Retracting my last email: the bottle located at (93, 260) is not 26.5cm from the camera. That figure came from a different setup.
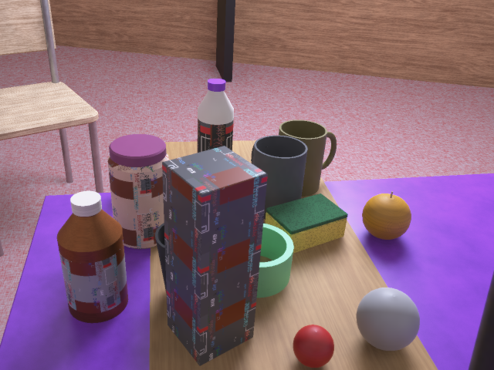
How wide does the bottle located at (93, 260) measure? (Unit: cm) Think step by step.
Distance from the camera ≈ 51.9 cm
Opposite edges: (60, 259), (123, 254)
Apparent size = √((123 - 60)² + (259 - 254)²) = 63 px
Focal length ≈ 480 px
Real size = distance from the camera × apparent size / focal length = 51.9 × 63 / 480 = 6.8 cm
